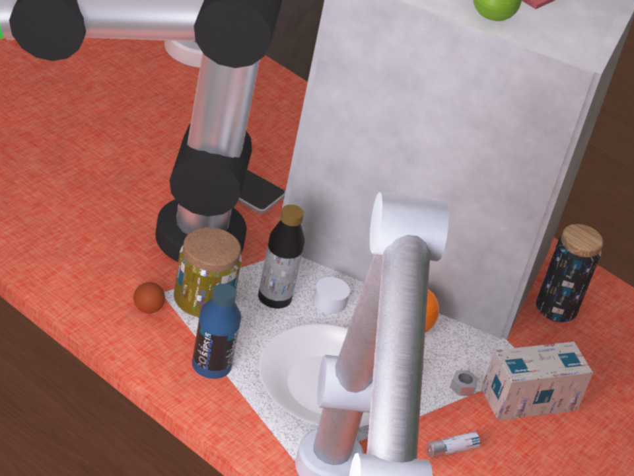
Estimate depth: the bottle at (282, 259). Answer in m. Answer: 1.97
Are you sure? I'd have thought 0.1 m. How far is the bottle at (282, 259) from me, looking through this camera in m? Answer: 1.97
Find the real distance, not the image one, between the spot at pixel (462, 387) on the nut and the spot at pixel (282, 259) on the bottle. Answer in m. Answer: 0.3
